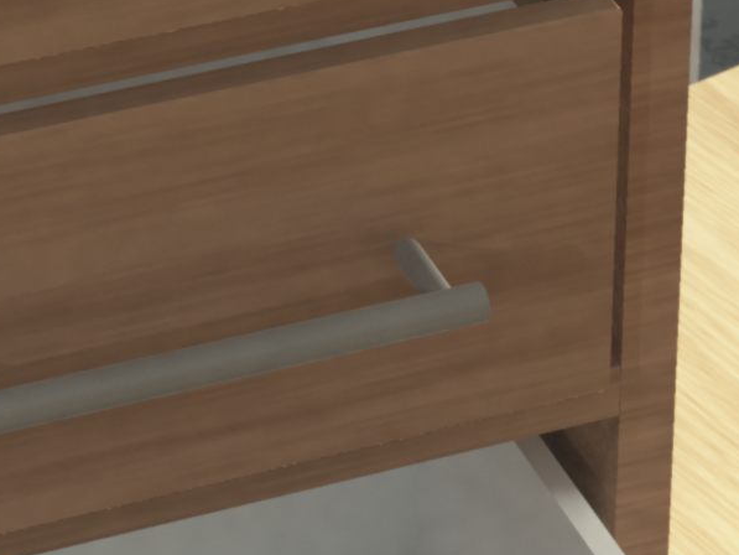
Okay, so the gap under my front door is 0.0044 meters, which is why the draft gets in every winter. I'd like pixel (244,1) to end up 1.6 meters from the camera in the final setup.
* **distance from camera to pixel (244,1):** 1.2 meters
